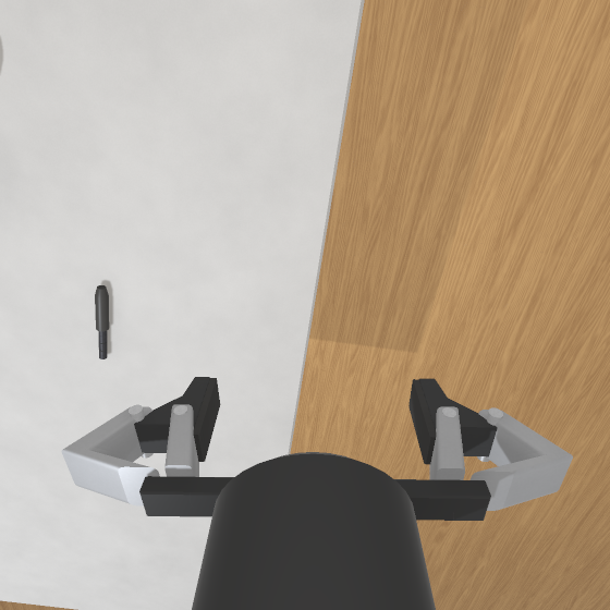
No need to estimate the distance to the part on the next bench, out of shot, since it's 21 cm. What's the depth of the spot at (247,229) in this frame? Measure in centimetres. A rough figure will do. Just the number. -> 31
